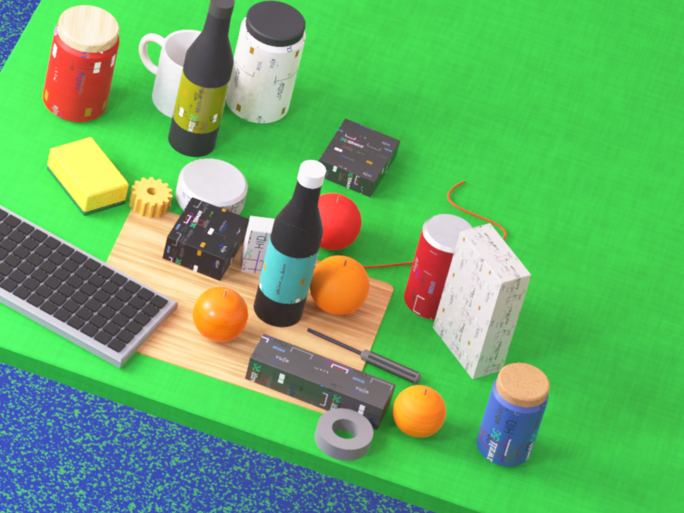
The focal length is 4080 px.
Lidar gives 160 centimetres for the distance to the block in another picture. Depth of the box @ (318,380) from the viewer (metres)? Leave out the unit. 4.76
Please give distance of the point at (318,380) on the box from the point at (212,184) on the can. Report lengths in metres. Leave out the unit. 0.34
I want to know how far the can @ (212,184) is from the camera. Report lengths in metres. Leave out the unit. 4.97
